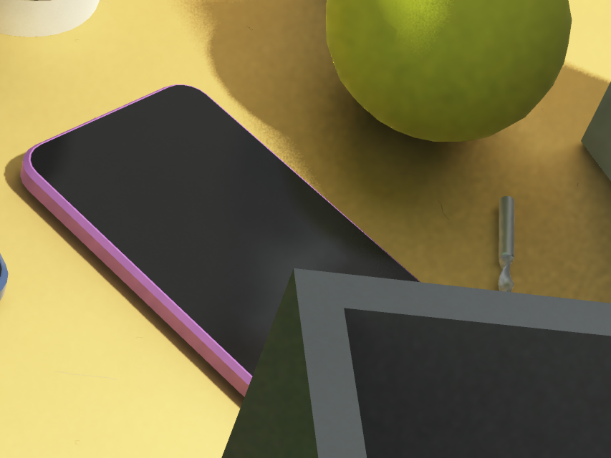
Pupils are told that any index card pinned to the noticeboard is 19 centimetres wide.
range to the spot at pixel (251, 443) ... 37 centimetres
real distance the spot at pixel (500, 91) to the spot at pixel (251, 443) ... 21 centimetres
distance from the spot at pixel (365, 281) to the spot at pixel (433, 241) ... 20 centimetres
